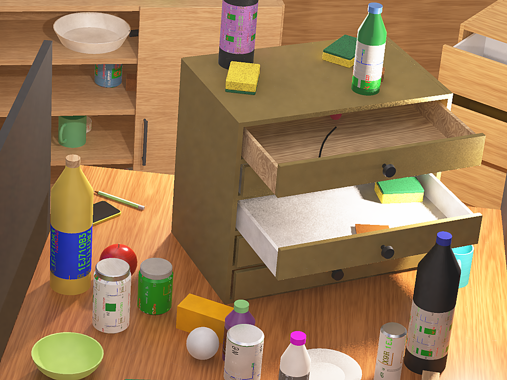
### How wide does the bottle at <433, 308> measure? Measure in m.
0.09 meters

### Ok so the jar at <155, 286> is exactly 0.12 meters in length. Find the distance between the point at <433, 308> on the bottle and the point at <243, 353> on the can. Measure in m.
0.39 meters

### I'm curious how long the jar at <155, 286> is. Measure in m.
0.12 meters

